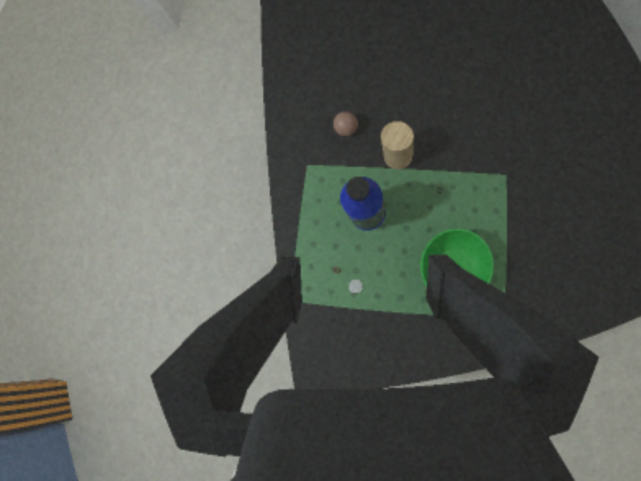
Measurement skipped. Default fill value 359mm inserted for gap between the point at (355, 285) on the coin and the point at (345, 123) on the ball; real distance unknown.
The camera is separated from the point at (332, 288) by 571mm.
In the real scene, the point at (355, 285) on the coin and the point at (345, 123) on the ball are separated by 266mm, point to point.
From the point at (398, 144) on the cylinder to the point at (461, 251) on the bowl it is 194mm.
